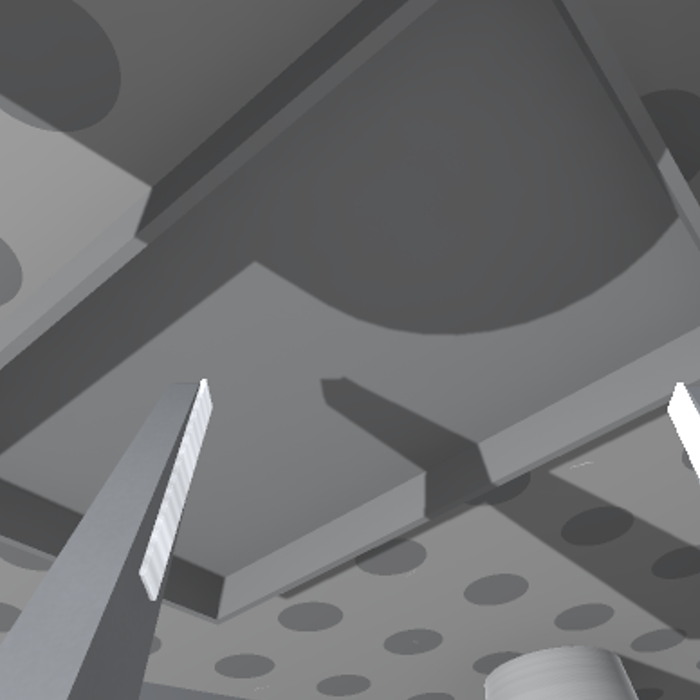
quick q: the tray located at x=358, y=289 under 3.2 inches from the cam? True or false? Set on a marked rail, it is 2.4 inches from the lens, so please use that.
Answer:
true
